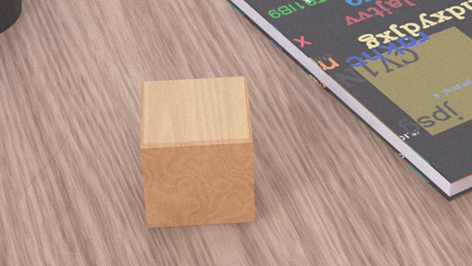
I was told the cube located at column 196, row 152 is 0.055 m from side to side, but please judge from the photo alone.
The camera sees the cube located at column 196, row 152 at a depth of 0.532 m.
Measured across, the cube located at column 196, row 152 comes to 0.044 m.
